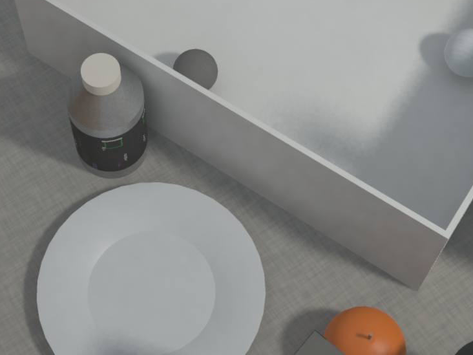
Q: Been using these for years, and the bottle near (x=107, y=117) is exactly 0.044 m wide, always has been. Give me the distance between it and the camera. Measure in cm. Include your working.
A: Physical size = 4.4 cm, as given
Edges: (70, 123), (144, 108)
Size in pixels = sqrt((144 - 70)^2 + (123 - 108)^2) = 76 px
Focal length ≈ 1070 px
Distance from the camera = focal length * physical size / size in pixels = 1070 * 4.4 / 76 = 61.9 cm
